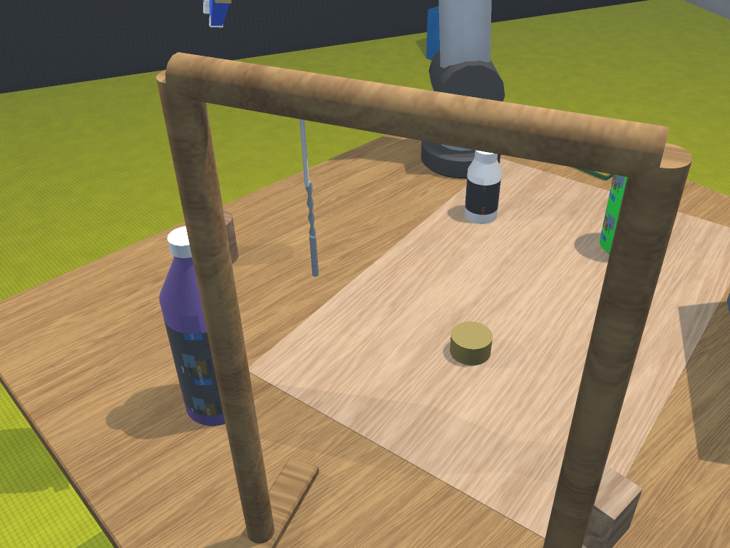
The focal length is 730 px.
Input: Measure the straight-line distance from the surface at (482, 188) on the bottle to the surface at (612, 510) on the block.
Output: It comes to 0.498 meters.
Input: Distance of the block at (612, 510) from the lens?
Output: Around 0.578 meters.
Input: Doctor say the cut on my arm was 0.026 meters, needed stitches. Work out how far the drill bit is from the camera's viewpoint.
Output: It's about 0.401 meters away.
